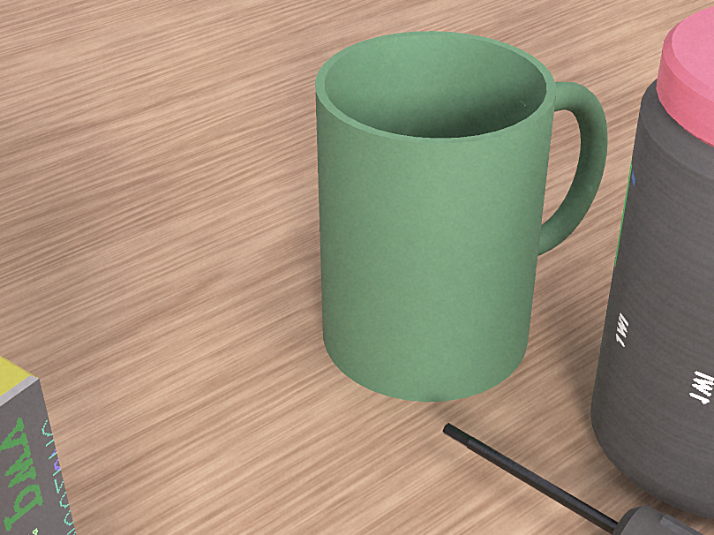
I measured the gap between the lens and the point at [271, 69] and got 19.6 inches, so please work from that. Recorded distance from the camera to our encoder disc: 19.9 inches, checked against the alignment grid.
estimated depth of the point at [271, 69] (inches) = 19.6
